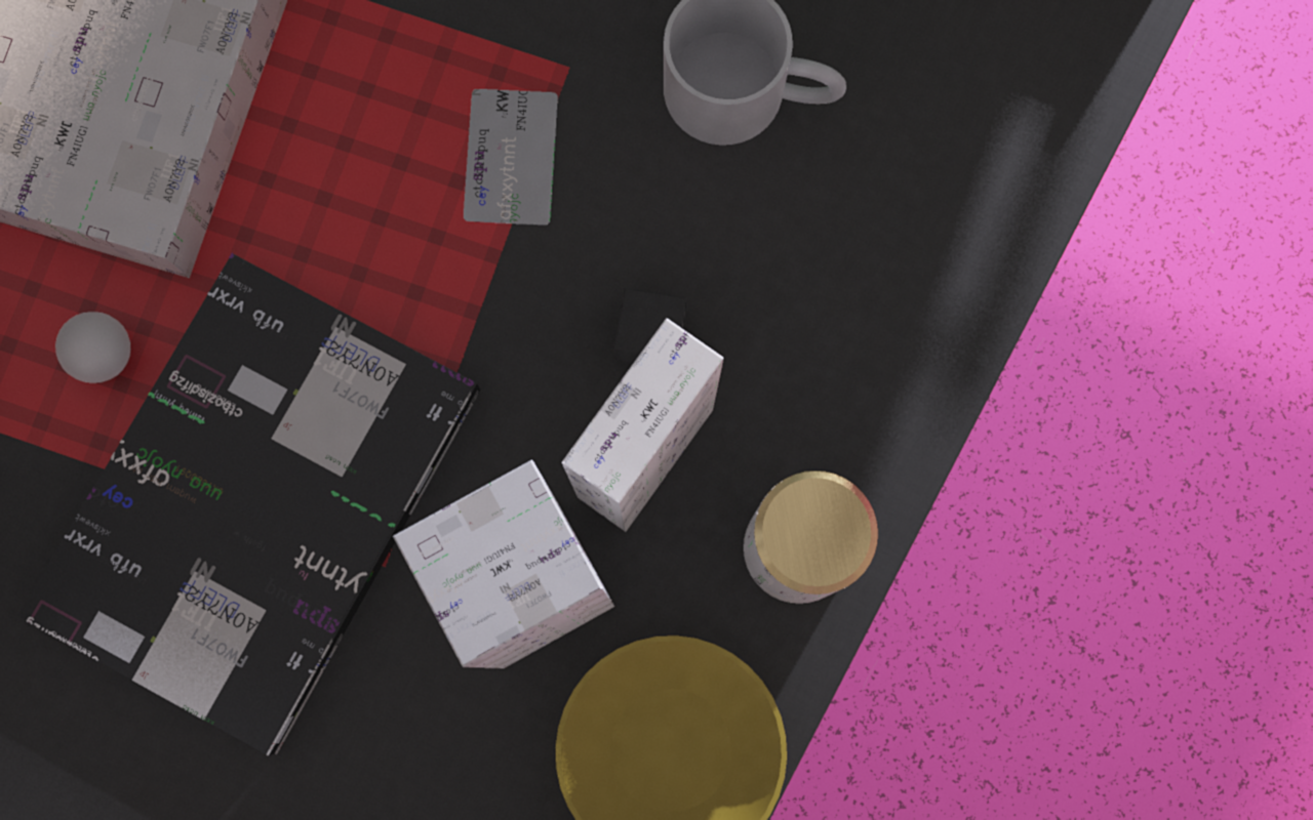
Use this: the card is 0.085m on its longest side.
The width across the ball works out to 0.042m.
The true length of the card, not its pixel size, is 0.085m.
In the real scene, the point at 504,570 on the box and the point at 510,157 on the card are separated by 0.347m, point to point.
